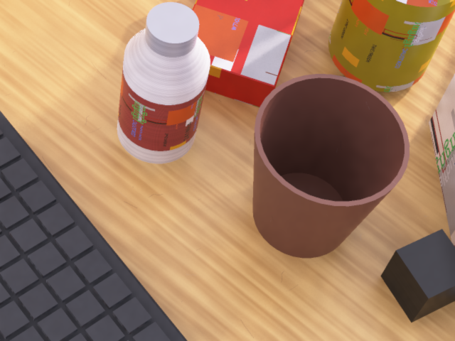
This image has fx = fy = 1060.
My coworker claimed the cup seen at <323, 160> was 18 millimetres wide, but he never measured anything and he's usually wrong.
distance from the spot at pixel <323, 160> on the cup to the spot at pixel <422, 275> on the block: 101 millimetres
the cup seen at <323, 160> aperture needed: 86 millimetres
